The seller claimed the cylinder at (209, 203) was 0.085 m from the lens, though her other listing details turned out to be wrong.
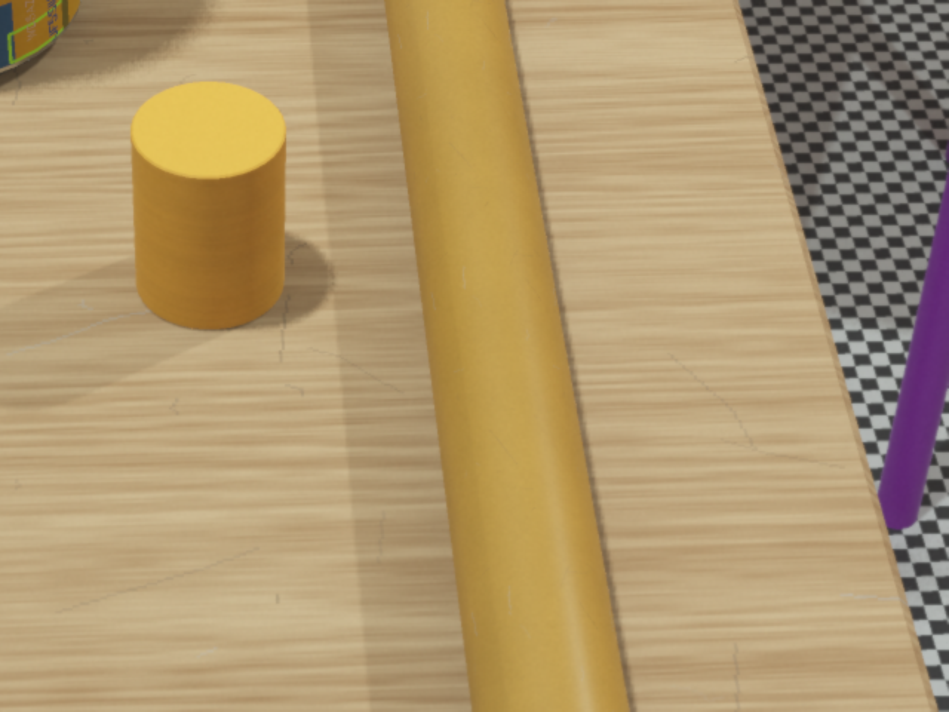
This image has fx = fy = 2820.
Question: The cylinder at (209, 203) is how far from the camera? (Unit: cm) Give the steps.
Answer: Physical size: about 2.8 cm
Endpoints: (134, 205), (283, 205)
Size in the image = 283 - 134 = 149 px
Distance from the camera = focal length * physical size / size in the image = 2820 * 2.8 / 149 = 53.0 cm
